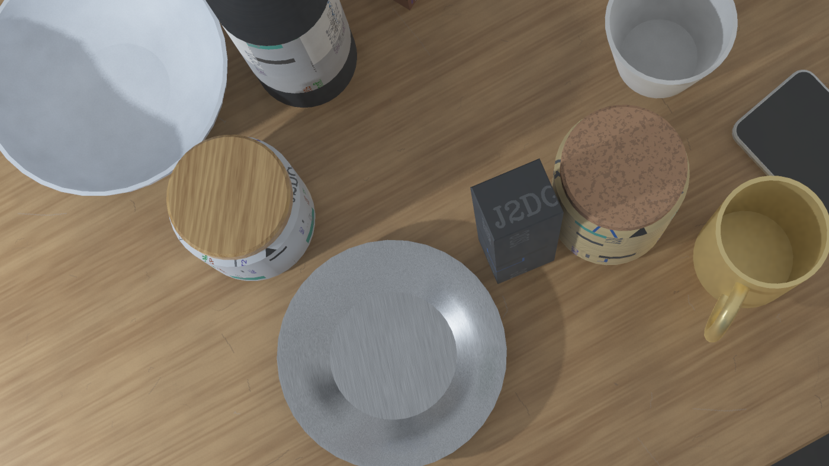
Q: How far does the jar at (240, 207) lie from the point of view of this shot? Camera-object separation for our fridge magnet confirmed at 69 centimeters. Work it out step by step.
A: Real span ≈ 8.8 cm
Opposite edges: (188, 250), (291, 167)
Span in the image = √((291 − 188)² + (250 − 167)²) = 132 px
Focal length ≈ 1370 px
Depth = focal length × real span / span in the image = 1370 × 8.8 / 132 = 91.3 cm
